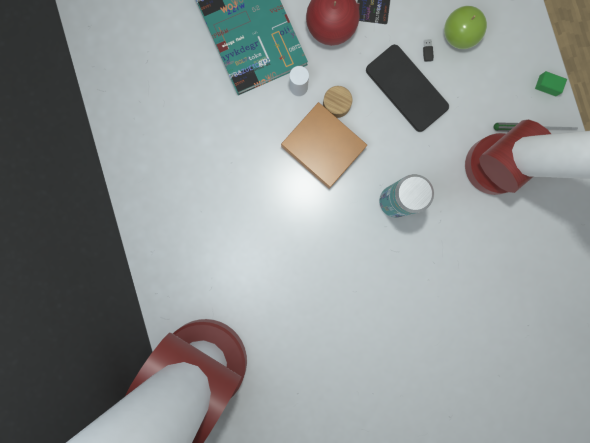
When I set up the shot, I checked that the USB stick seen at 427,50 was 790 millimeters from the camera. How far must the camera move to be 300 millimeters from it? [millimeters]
490

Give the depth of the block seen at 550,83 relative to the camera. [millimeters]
775

